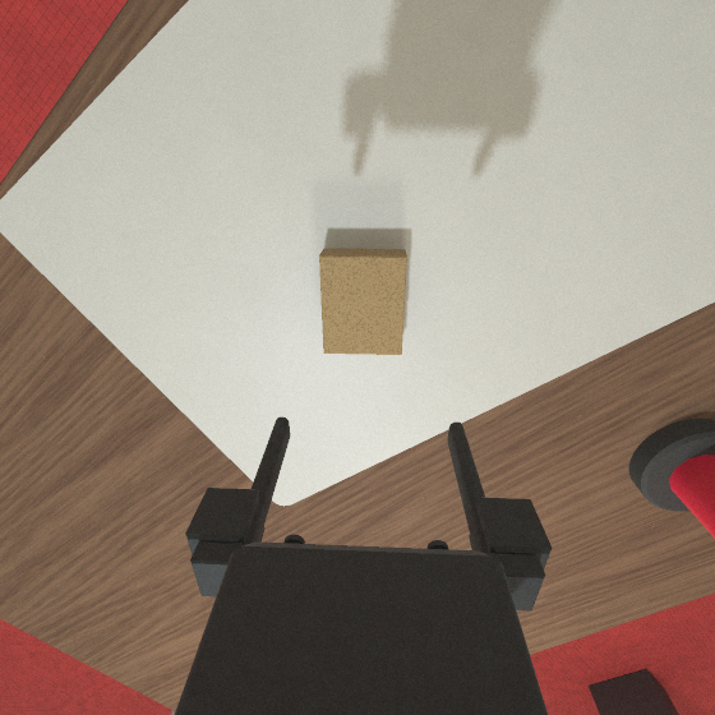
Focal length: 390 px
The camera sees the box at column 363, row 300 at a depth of 27 cm.
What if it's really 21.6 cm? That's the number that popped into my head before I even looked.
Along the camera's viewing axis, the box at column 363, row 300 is 27 cm out.
